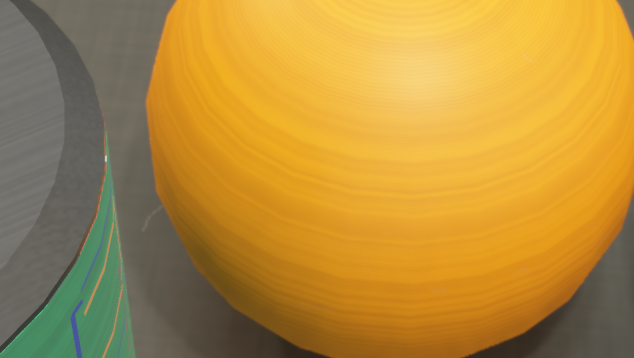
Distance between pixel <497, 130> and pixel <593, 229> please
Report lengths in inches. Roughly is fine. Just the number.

1

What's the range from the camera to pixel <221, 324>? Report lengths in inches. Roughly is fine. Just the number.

12

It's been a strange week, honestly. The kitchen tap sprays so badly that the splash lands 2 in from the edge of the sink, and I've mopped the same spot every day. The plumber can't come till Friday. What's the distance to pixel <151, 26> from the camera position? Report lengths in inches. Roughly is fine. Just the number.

14

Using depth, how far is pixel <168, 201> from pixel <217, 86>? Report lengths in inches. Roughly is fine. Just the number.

1

